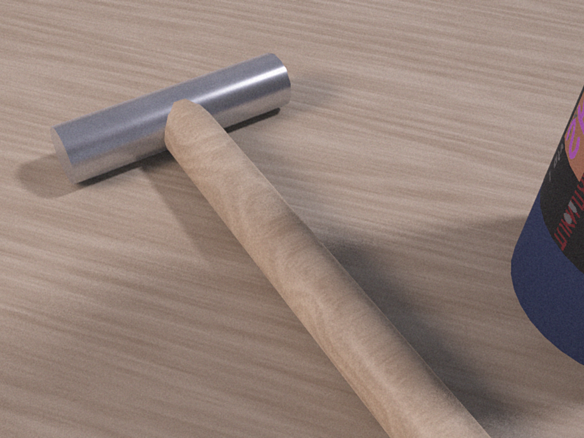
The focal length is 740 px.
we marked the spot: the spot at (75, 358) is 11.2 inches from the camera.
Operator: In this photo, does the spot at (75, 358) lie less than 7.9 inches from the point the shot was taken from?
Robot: No
